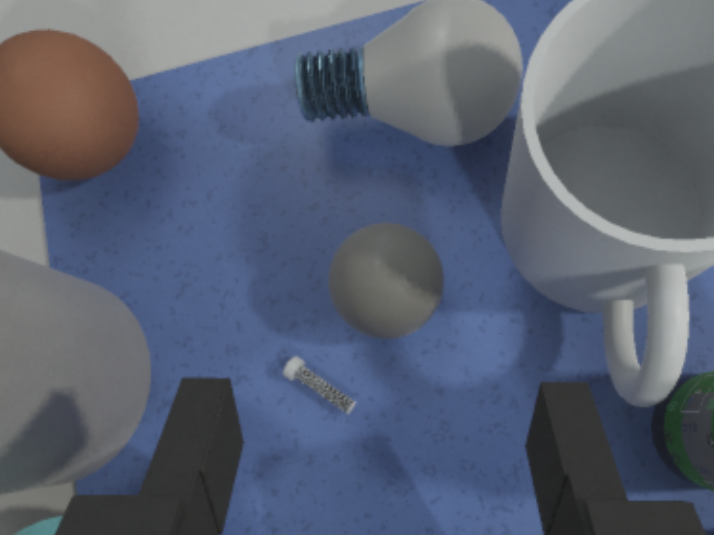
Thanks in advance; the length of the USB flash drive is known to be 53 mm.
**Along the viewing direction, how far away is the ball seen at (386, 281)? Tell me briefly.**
206 mm, roughly.

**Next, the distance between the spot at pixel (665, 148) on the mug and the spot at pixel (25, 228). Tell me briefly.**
About 274 mm apart.

